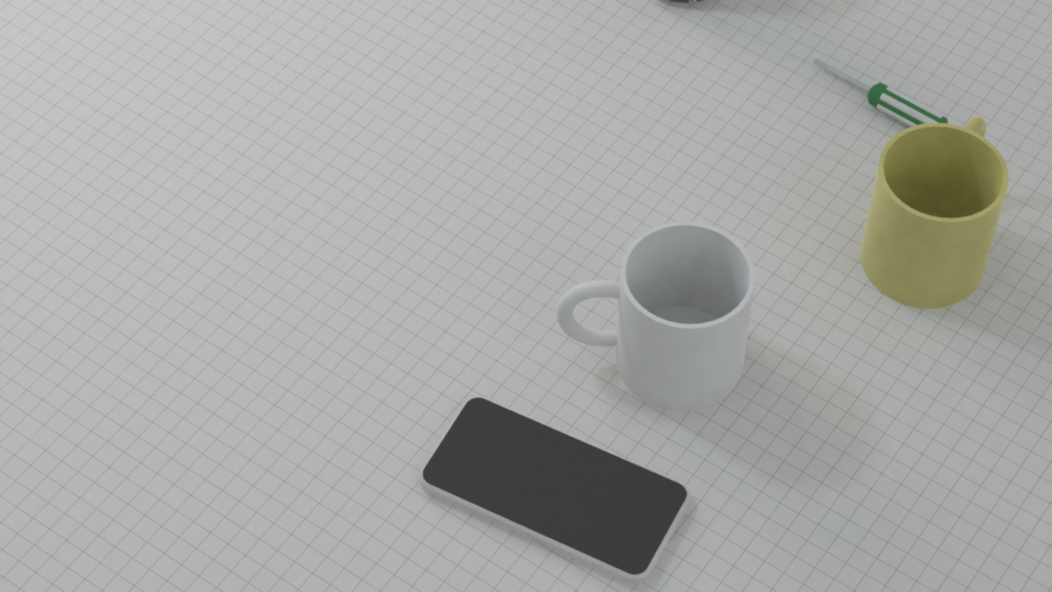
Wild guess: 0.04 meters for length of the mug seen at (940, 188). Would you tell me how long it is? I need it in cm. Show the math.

Depth ≈ 136.7 cm
Edge pixels: (916, 306), (953, 125)
Apparent size = √((953 − 916)² + (306 − 125)²) = 185 px
Focal length ≈ 2200 px
Actual size = depth × apparent size / focal length = 136.7 × 185 / 2200 = 11.5 cm
